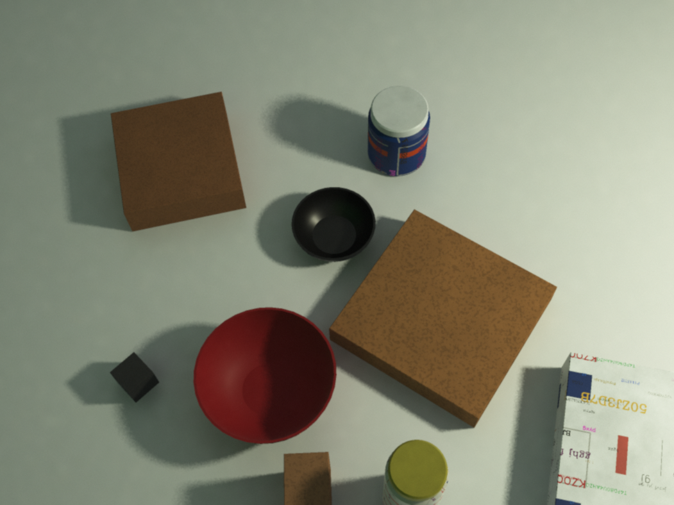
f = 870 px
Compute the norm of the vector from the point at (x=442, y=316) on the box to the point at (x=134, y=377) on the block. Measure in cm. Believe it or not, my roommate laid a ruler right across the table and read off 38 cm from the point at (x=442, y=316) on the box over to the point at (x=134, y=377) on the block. 38
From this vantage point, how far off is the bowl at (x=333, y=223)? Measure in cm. 116.7
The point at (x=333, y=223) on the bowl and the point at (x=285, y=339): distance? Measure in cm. 18.4
